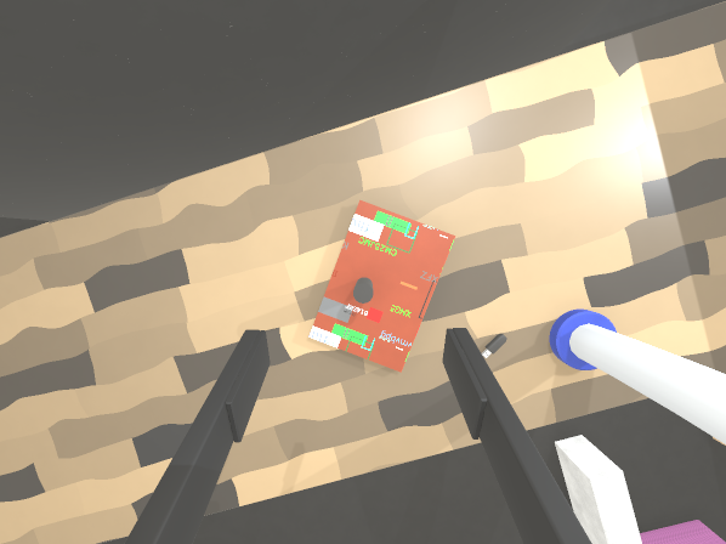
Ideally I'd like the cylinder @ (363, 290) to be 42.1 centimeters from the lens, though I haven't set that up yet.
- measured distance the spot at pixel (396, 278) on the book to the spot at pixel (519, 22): 82 centimeters
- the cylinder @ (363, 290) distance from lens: 38.6 centimeters
